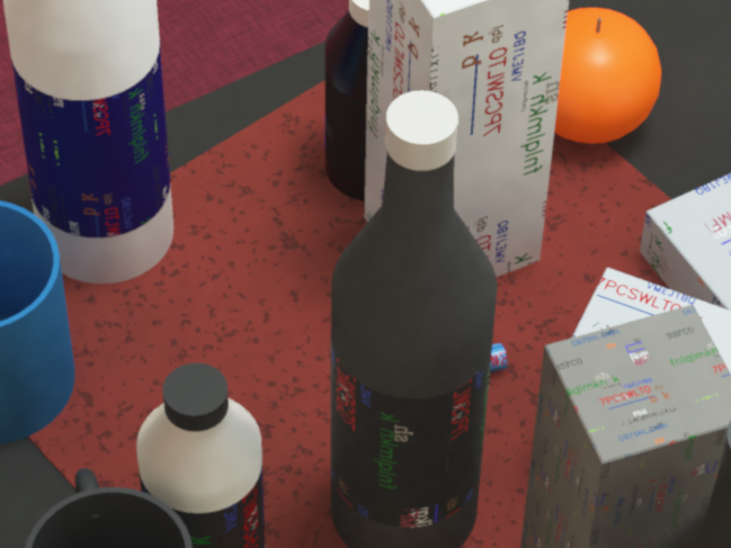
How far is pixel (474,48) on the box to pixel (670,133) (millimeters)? About 263 mm apart.
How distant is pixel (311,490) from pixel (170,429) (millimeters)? Approximately 152 mm.
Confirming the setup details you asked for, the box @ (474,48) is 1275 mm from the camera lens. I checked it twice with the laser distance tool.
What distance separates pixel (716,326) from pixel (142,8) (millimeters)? I get 346 mm.
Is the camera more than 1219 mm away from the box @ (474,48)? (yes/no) yes
